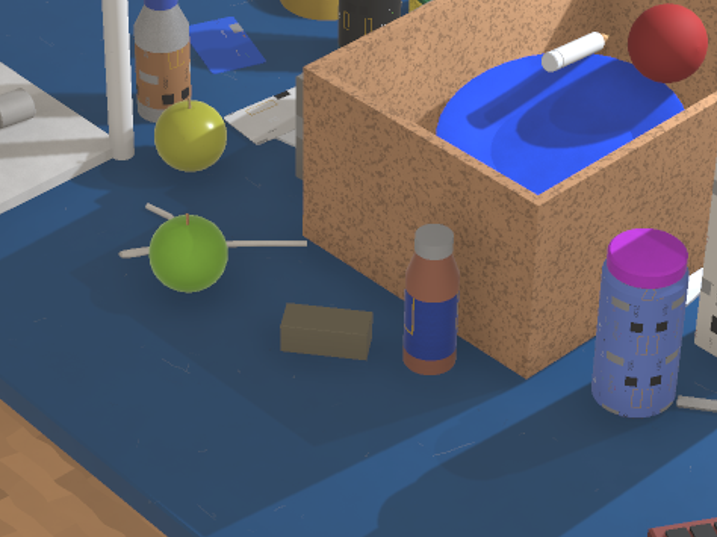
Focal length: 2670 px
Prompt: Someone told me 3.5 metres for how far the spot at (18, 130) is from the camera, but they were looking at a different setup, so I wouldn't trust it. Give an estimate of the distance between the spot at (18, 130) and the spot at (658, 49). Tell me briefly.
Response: approx 0.57 metres

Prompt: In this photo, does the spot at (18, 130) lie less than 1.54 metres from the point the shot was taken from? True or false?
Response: False

